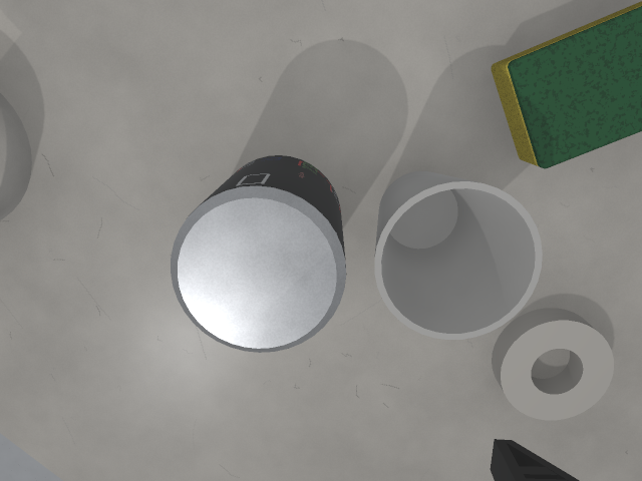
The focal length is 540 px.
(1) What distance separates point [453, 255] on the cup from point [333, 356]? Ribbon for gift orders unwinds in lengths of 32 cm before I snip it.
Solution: Measured point to point, point [453, 255] on the cup and point [333, 356] are 10.7 cm apart.
